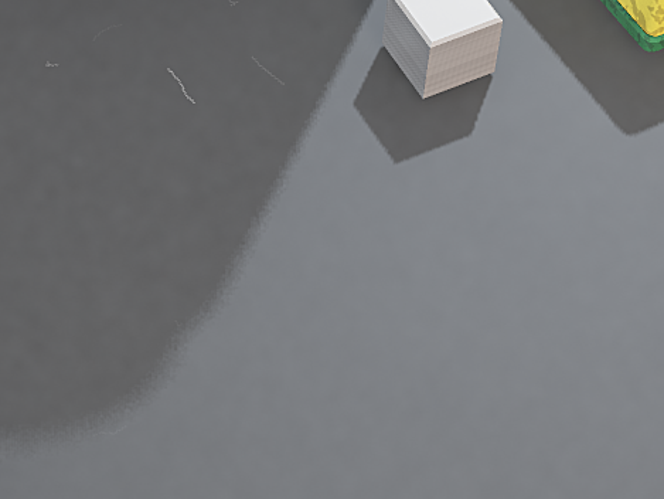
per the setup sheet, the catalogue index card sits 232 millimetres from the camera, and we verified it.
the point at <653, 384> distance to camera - 1060 millimetres
